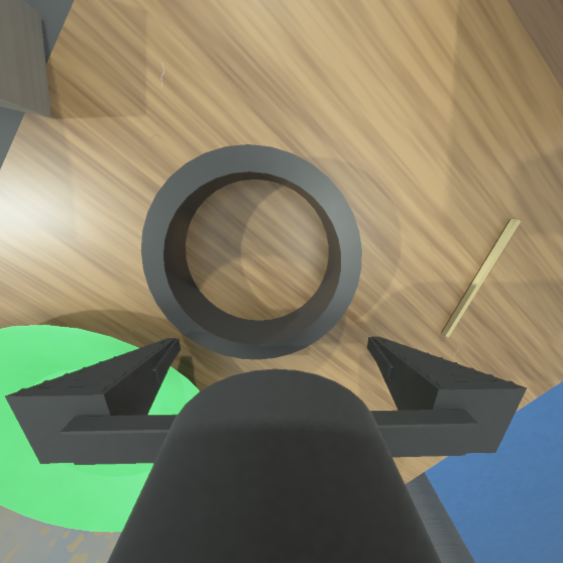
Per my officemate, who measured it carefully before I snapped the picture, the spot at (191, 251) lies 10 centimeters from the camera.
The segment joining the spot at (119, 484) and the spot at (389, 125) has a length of 25 centimeters.
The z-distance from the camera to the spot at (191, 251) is 10 centimeters.
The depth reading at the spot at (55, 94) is 8 centimeters.
